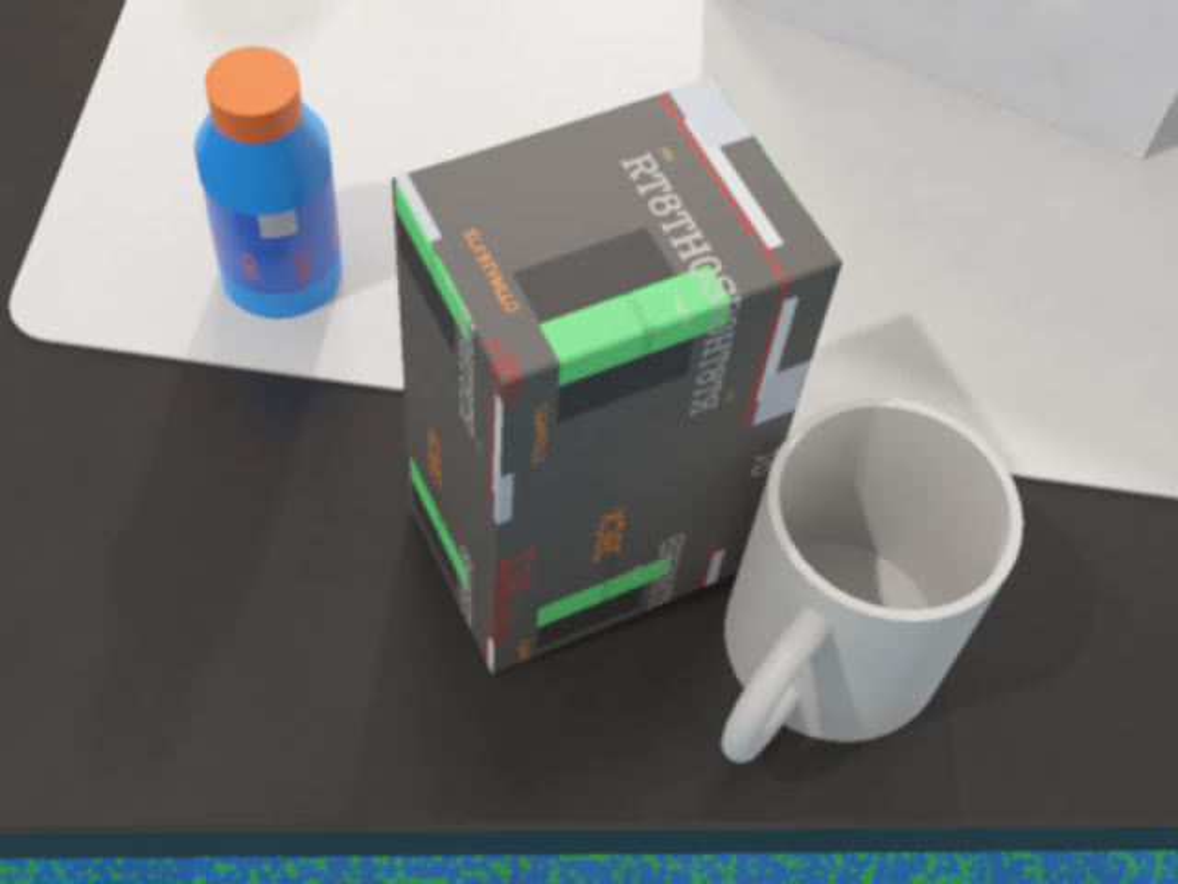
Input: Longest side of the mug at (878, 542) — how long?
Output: around 111mm
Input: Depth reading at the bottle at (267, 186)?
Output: around 526mm
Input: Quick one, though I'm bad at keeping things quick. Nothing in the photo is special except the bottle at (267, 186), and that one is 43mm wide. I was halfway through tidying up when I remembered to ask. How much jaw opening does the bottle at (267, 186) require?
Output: 43mm
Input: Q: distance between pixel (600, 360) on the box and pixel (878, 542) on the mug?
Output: around 184mm
